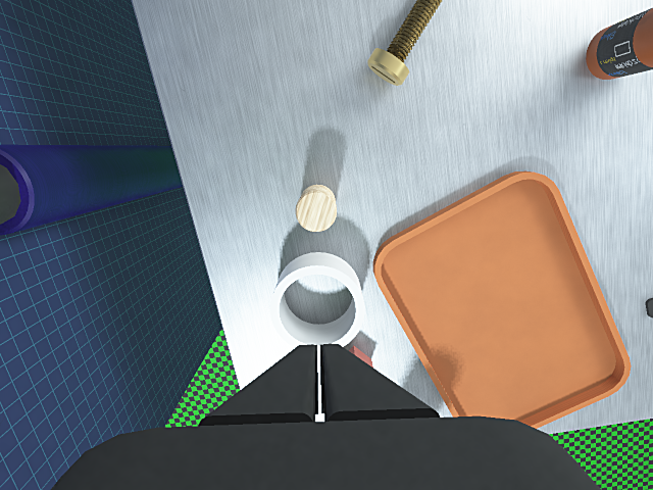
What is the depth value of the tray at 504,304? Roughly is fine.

The camera depth at the tray at 504,304 is 42 cm.

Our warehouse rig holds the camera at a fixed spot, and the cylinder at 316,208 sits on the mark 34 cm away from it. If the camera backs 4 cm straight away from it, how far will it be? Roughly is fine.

Going by the figure you gave, it's 38 cm.

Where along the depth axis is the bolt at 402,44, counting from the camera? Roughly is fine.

The bolt at 402,44 has a depth from the camera of 34 cm.

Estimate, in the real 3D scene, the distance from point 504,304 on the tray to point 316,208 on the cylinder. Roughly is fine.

Point 504,304 on the tray and point 316,208 on the cylinder are 24 cm apart.

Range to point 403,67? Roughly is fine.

Point 403,67 is at a depth of 34 cm.

